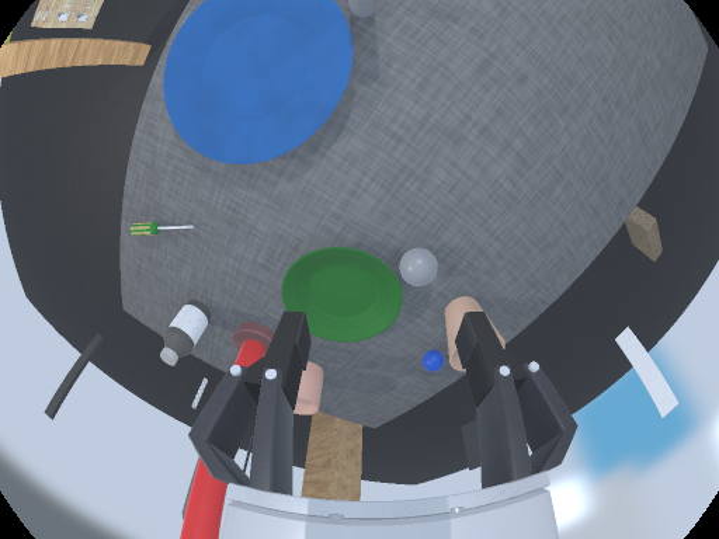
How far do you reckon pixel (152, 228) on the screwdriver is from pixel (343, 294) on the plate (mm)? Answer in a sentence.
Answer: Measured point to point, pixel (152, 228) on the screwdriver and pixel (343, 294) on the plate are 315 millimeters apart.
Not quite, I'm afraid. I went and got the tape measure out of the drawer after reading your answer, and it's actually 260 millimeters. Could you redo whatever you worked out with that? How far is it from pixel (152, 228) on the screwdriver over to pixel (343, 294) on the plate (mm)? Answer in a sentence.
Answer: Measured in 3D, the distance from pixel (152, 228) on the screwdriver to pixel (343, 294) on the plate is 260 millimeters.
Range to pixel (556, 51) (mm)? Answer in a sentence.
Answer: The depth of pixel (556, 51) is 146 millimeters.
